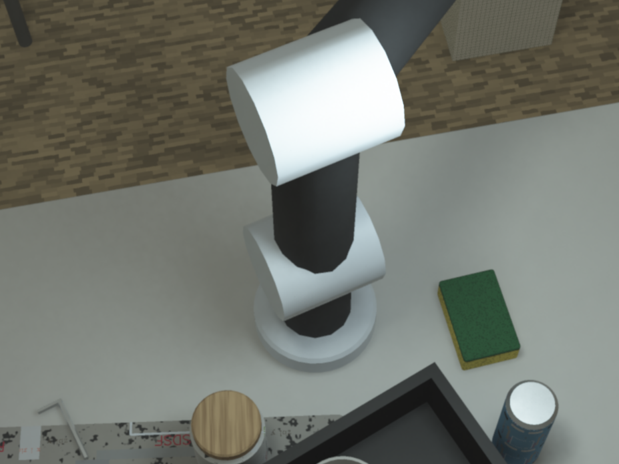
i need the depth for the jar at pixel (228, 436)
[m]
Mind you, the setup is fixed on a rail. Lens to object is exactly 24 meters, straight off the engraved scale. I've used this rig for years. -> About 1.315 meters, going by the photo. Is 24 meters a typo?
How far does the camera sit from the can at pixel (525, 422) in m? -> About 1.279 meters.
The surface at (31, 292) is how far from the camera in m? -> About 1.503 meters.
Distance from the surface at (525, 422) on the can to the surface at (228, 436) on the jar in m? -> About 0.299 meters.
